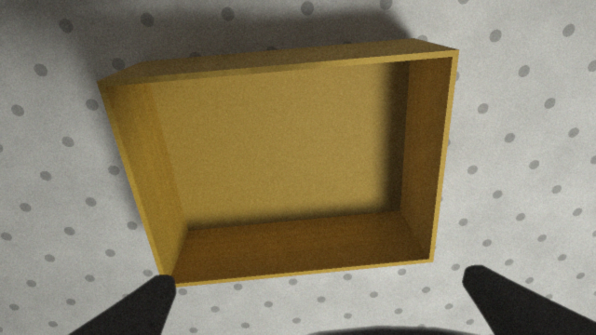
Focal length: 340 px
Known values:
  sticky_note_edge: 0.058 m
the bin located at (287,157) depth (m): 0.253
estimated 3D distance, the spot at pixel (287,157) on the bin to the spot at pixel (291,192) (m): 0.029
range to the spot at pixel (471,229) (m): 0.295
